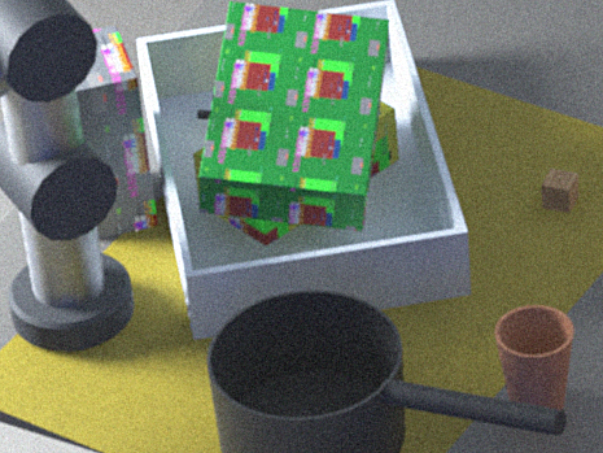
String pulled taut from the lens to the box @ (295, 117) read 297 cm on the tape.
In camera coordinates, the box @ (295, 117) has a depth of 297 cm.
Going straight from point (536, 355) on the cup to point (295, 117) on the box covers 37 cm.
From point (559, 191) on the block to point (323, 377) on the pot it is 32 cm.
